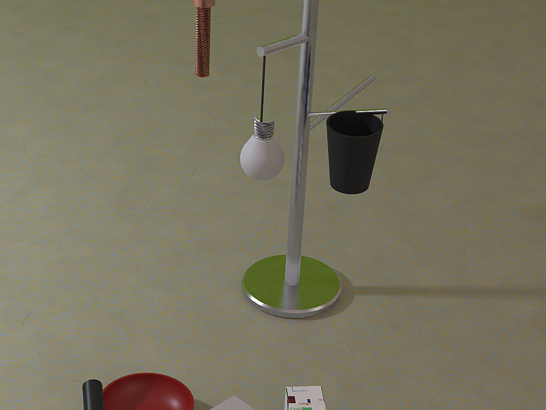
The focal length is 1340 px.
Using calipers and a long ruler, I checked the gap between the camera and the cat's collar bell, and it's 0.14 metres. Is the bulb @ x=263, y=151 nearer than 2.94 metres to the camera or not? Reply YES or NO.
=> YES
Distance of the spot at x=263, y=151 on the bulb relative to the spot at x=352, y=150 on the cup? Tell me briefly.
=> approx 0.12 metres
